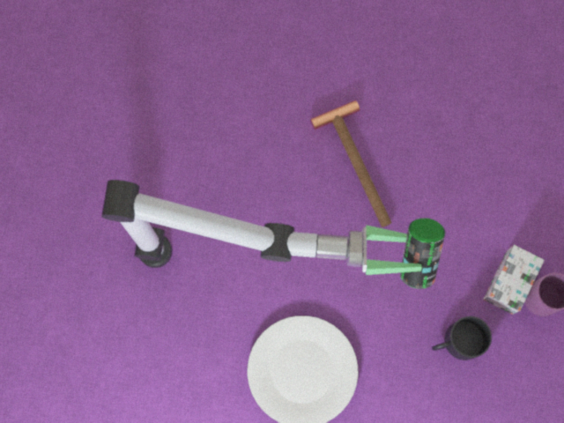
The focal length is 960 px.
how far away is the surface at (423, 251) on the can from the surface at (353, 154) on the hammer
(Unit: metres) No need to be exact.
Roughly 0.5 m.

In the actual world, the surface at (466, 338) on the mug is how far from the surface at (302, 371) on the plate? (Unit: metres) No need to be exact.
Estimated: 0.4 m.

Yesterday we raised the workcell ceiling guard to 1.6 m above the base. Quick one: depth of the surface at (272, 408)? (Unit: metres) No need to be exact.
That's 2 m.

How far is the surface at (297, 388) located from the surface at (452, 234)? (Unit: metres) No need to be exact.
That's roughly 0.5 m.

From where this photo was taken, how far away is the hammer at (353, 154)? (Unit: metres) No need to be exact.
The camera is 2.1 m from the hammer at (353, 154).

